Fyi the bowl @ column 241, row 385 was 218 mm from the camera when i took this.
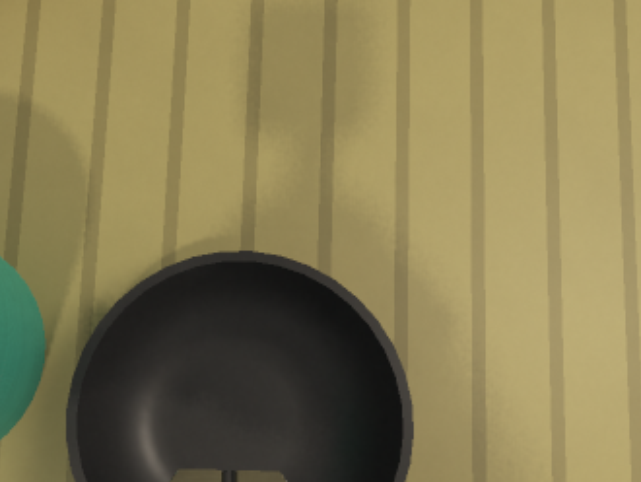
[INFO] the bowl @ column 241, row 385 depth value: 218 mm.
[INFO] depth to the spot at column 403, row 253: 242 mm.
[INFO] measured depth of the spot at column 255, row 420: 216 mm.
